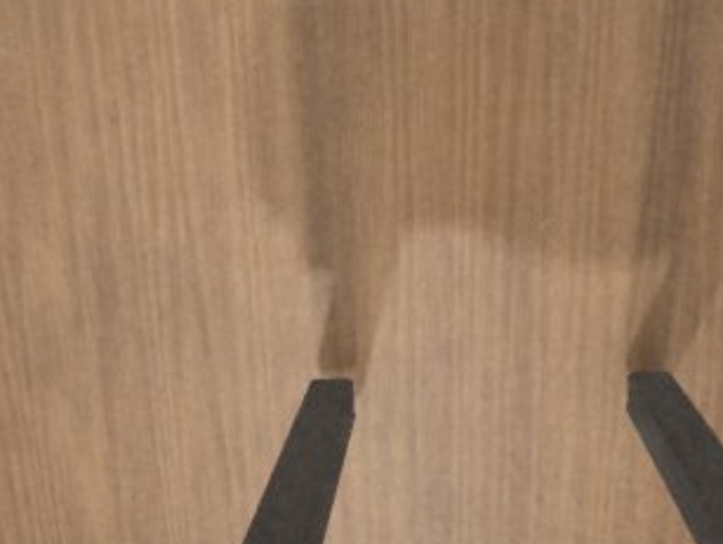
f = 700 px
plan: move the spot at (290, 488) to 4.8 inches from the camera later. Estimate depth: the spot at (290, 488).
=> approximately 4.5 inches
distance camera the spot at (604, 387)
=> approximately 6 inches
